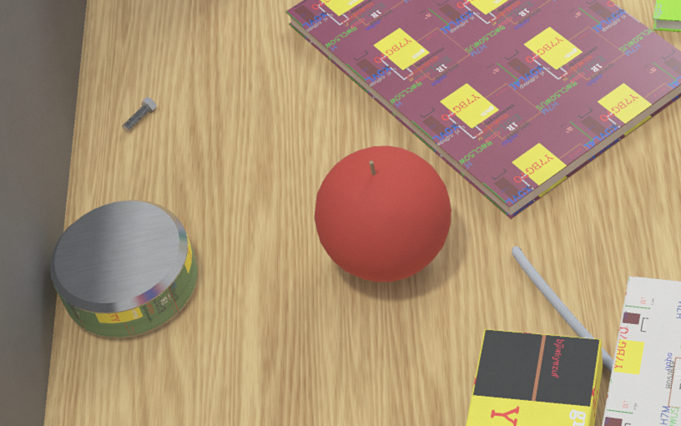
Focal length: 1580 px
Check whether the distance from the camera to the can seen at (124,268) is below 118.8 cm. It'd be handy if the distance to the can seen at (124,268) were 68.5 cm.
Yep
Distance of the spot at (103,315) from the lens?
93.7 cm
